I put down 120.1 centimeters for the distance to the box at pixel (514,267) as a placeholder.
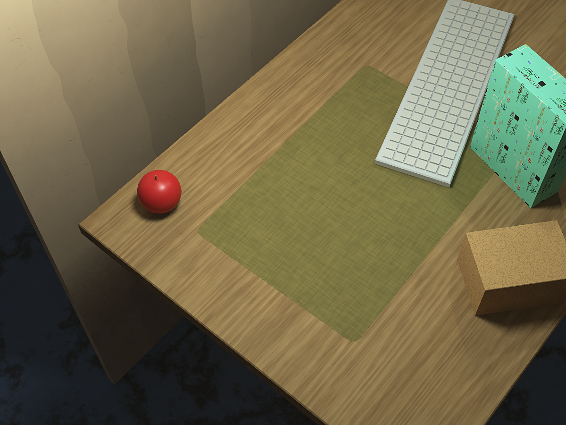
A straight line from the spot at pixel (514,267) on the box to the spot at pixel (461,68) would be 45.4 centimeters long.
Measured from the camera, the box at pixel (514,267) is 114.2 centimeters away.
